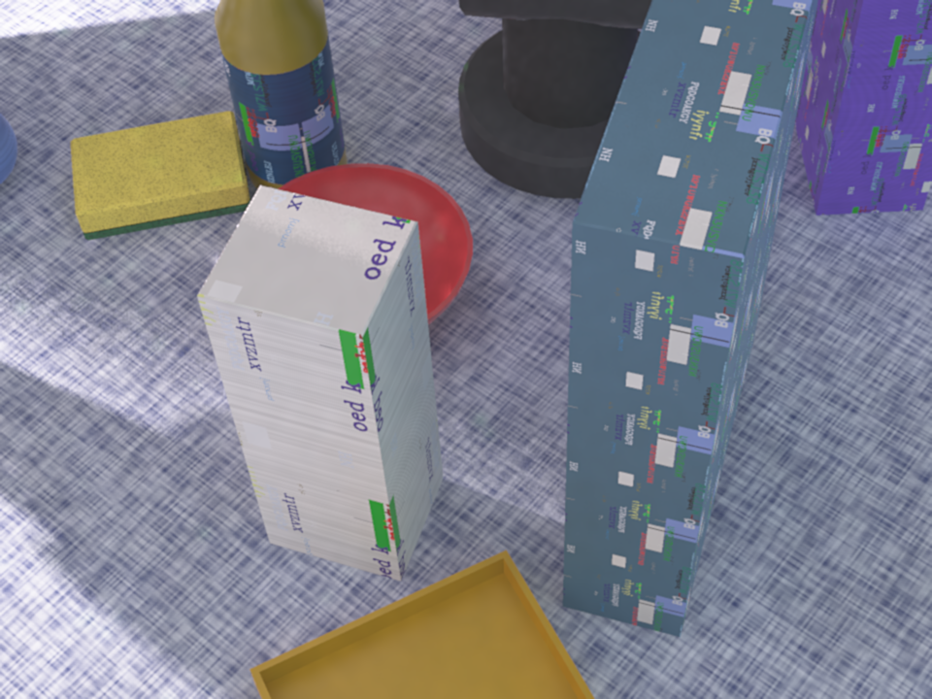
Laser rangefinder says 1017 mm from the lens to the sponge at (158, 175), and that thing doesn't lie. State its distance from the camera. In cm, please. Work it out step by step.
Distance from the camera ≈ 101.7 cm (from the question)
There's nothing to calculate: the depth is 101.7 cm.
